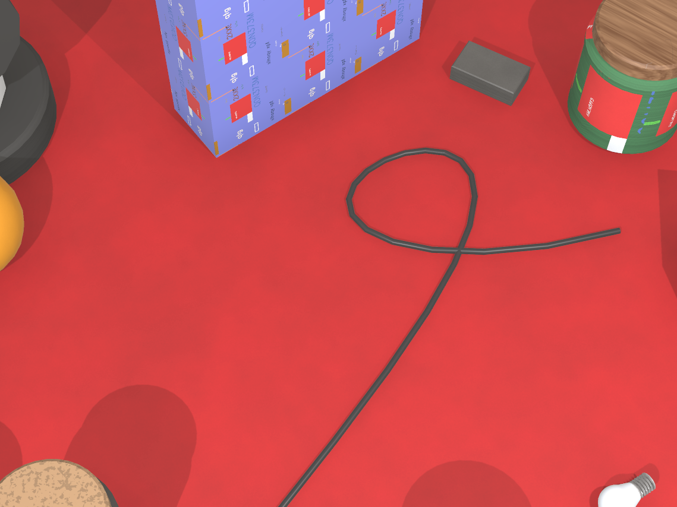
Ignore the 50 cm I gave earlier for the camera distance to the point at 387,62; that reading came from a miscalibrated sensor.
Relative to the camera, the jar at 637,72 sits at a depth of 79 cm.
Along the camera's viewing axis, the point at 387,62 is 91 cm out.
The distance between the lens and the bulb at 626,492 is 72 cm.
